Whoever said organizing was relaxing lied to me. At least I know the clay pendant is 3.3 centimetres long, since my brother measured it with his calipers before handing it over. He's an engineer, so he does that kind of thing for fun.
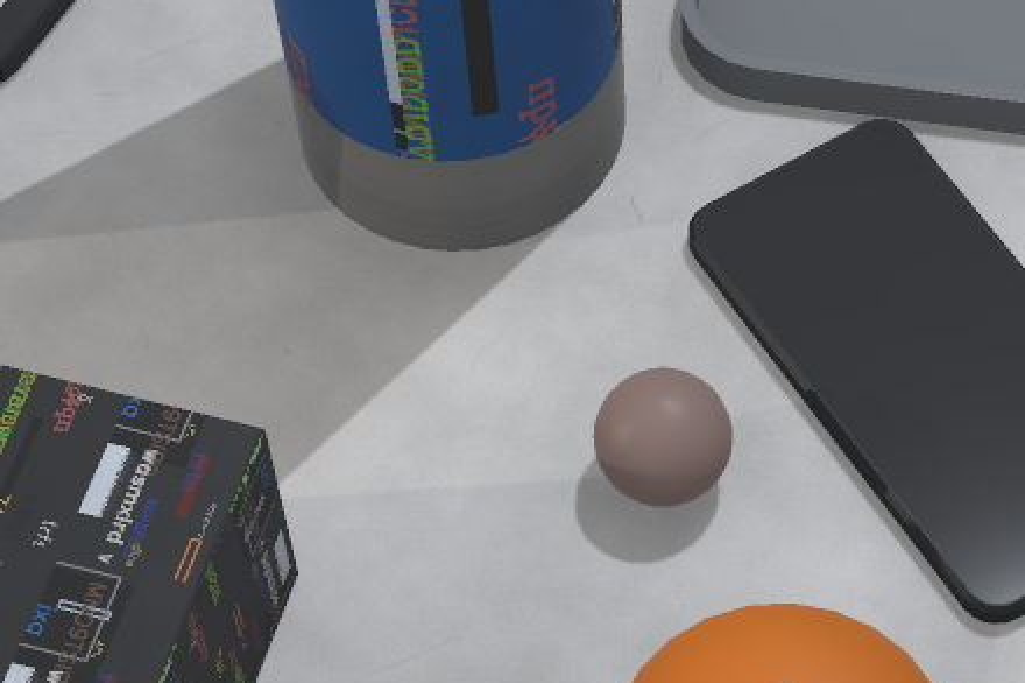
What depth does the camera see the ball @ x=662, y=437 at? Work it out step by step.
True size: about 3.3 cm
Opposite edges: (595, 438), (730, 438)
Apparent size = 730 - 595 = 135 px
Focal length: about 3220 px
Depth = focal length * true size / apparent size = 3220 * 3.3 / 135 = 78.7 cm
